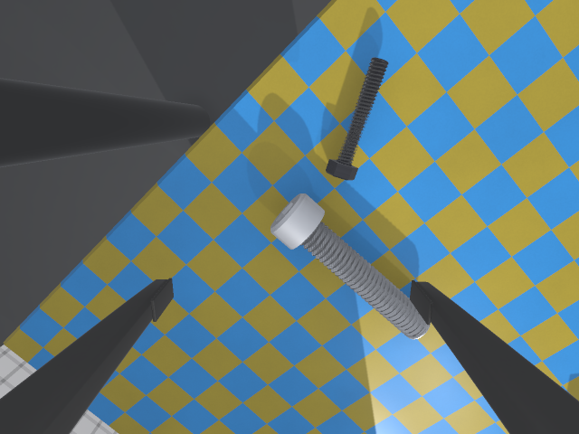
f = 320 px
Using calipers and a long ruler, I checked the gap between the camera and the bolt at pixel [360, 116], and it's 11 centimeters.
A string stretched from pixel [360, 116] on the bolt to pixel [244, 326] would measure 10 centimeters.
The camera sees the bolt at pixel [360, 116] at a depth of 11 centimeters.
